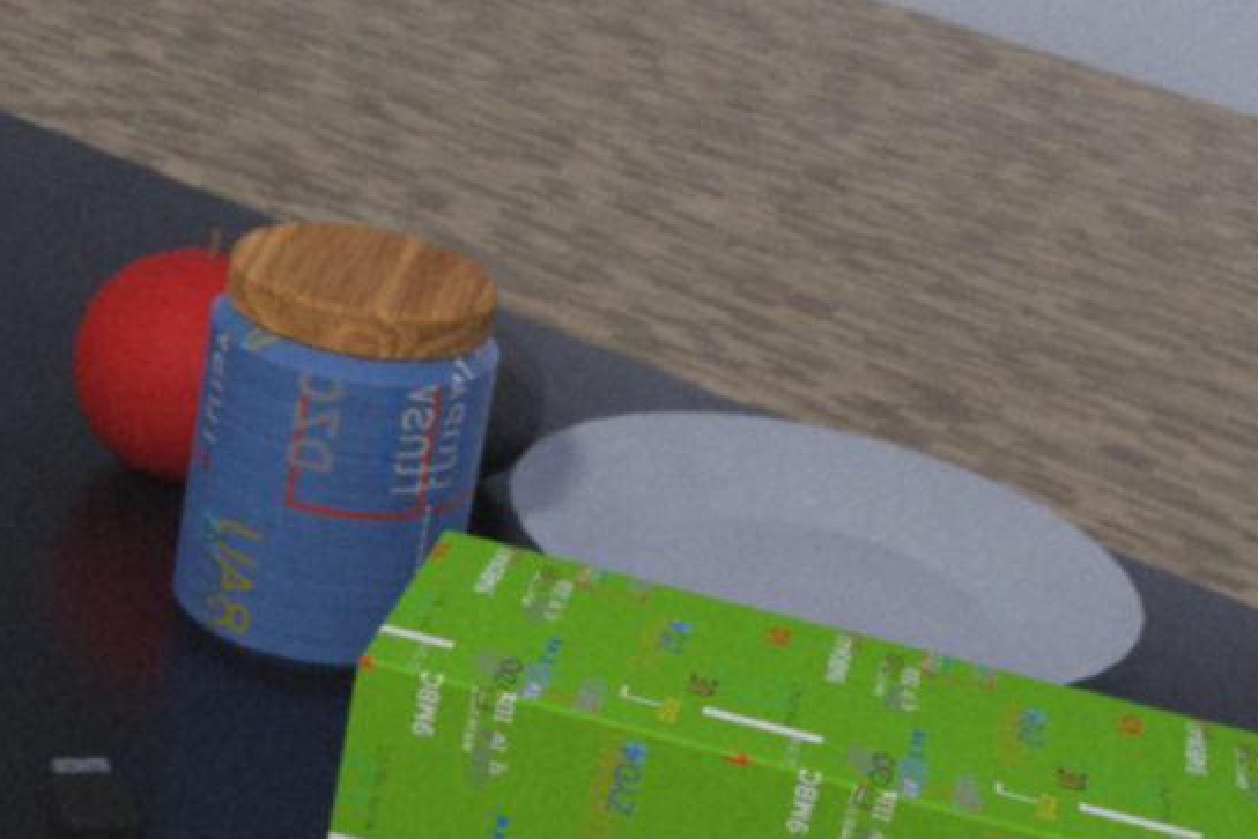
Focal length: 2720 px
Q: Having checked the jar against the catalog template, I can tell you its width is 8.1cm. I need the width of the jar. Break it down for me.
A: Real size = 8.1 cm (from the question)
So the width is 8.1 cm.
